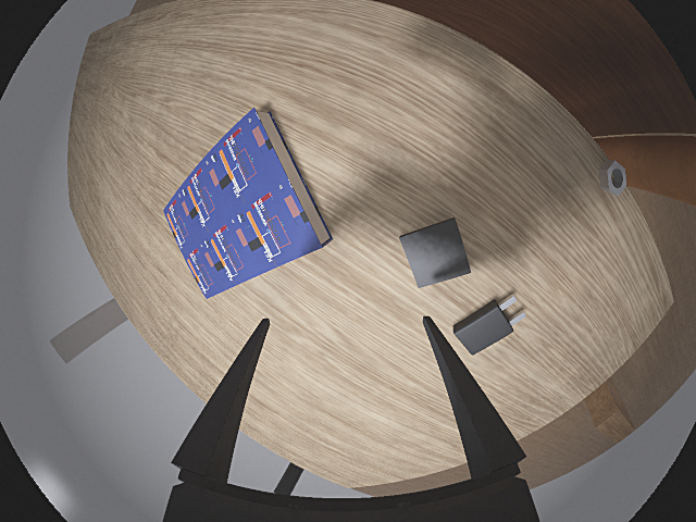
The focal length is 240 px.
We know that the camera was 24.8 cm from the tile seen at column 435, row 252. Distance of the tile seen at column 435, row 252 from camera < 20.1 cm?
No.
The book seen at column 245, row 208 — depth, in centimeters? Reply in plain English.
The book seen at column 245, row 208 sits 27.6 cm from the camera.
